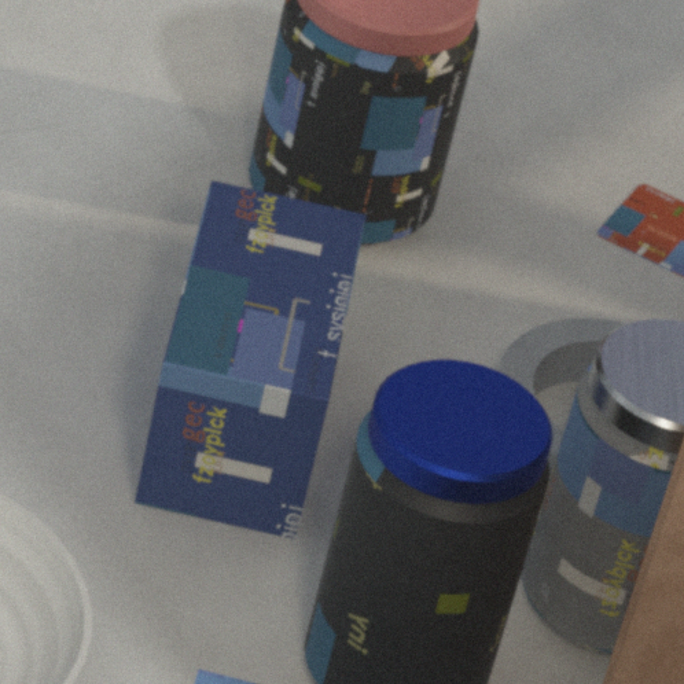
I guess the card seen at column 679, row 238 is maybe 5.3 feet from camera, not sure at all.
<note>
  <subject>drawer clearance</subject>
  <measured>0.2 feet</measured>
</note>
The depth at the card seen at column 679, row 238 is 5.4 feet.
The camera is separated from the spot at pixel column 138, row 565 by 4.6 feet.
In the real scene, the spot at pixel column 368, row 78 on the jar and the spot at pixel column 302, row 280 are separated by 0.4 feet, point to point.
